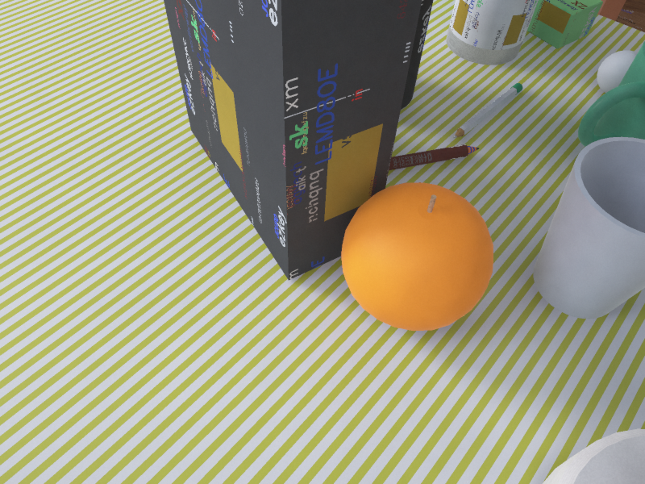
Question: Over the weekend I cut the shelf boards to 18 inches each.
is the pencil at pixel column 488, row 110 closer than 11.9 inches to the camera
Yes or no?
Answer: no

